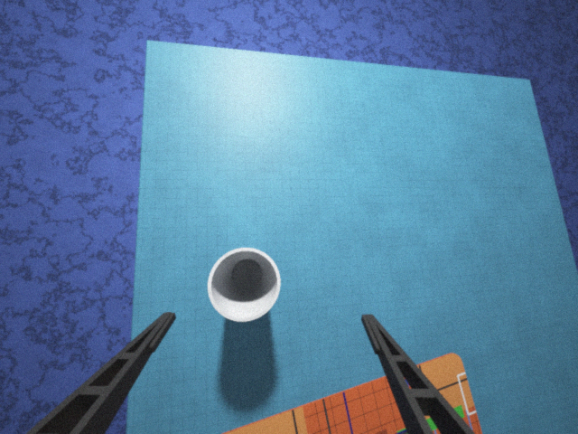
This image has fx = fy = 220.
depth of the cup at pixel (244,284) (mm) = 289
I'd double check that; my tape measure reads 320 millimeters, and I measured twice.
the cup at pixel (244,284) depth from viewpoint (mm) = 320
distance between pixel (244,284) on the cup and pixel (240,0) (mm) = 1606
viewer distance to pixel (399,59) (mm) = 1350
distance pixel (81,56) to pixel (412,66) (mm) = 1780
